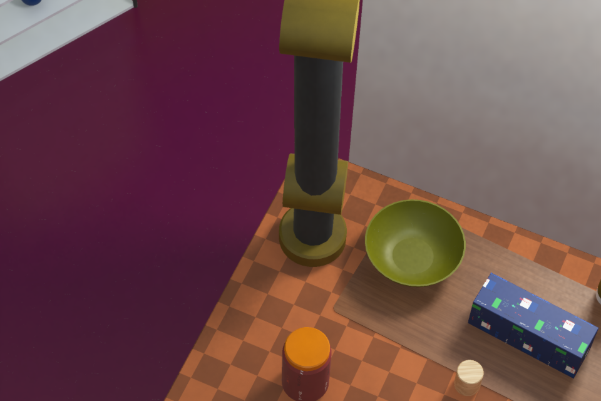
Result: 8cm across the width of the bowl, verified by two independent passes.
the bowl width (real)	8cm.
